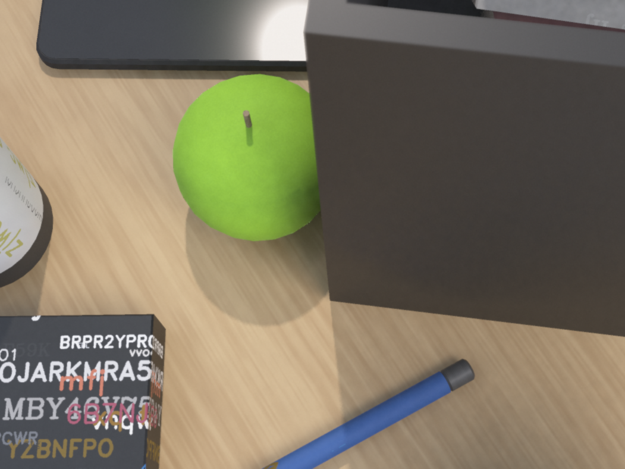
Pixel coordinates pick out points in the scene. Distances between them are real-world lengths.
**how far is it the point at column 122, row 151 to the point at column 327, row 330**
125 millimeters.

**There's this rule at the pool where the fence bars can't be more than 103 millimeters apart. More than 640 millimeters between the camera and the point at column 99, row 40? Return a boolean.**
False

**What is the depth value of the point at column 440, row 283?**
368 millimeters.

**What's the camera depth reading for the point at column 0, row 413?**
380 millimeters.

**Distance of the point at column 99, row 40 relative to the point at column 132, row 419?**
181 millimeters.

